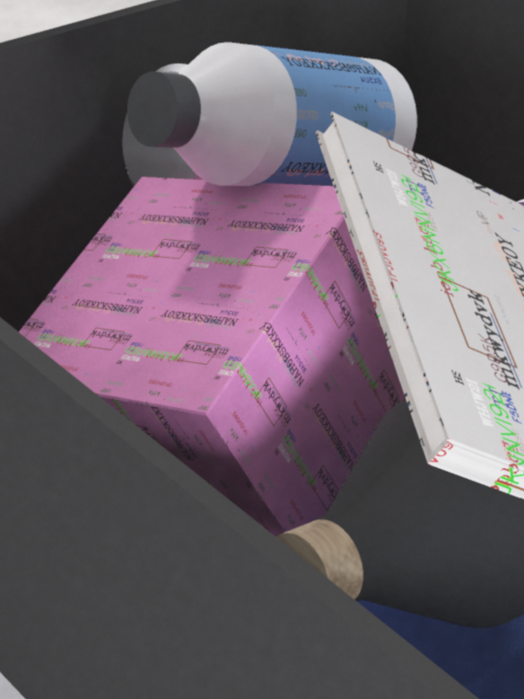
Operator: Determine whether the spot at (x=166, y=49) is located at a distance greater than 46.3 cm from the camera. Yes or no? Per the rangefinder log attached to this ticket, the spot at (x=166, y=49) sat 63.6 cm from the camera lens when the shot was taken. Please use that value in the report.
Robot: Yes
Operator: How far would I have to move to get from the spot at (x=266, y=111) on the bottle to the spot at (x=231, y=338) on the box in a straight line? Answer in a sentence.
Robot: The 3D distance between the spot at (x=266, y=111) on the bottle and the spot at (x=231, y=338) on the box comes to 8 cm.
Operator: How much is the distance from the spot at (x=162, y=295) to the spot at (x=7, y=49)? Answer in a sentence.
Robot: The direct distance between the spot at (x=162, y=295) and the spot at (x=7, y=49) works out to 12.7 cm.
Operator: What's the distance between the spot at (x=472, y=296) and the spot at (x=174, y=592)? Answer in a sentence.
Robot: The straight-line distance between the spot at (x=472, y=296) and the spot at (x=174, y=592) is 10.4 cm.
